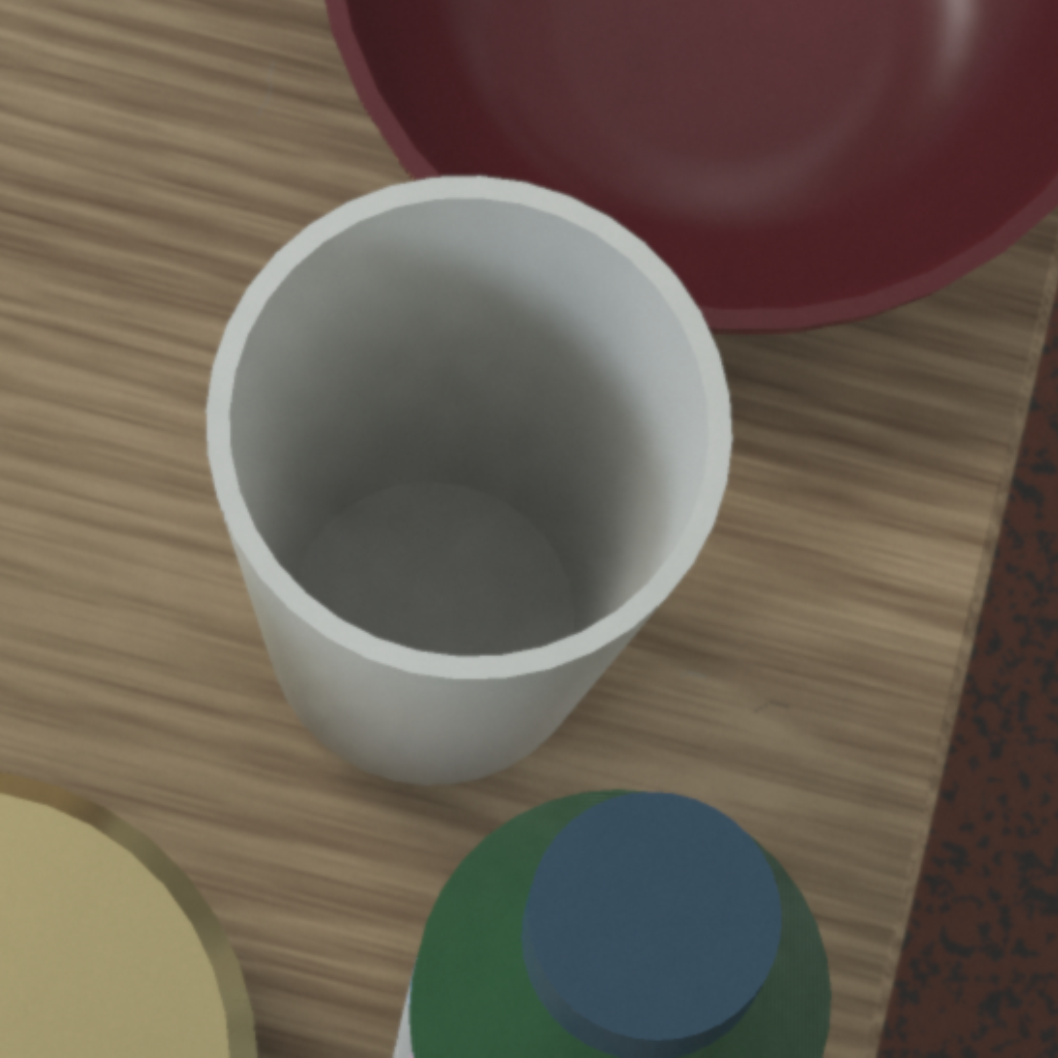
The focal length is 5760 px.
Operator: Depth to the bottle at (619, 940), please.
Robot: Roughly 68cm.
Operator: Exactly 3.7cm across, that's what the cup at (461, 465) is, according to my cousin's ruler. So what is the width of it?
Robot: 3.7cm.
